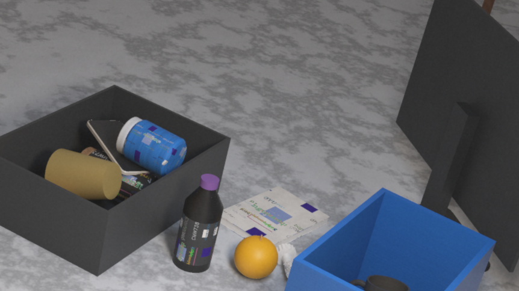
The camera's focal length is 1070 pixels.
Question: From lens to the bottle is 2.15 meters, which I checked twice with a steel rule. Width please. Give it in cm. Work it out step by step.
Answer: Distance = 215.0 cm, as given
Edges: (180, 218), (218, 227)
Size in the image = √((218 − 180)² + (227 − 218)²) = 39 px
True size = distance × size in the image / focal length = 215.0 × 39 / 1070 = 7.8 cm
